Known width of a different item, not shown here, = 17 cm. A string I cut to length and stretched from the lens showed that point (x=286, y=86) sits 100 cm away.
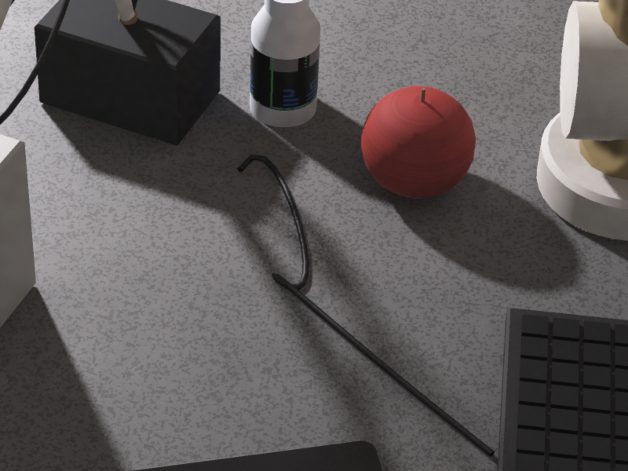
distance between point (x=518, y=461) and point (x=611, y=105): 18.4 cm
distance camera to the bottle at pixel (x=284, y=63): 99 cm
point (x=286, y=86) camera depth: 100 cm
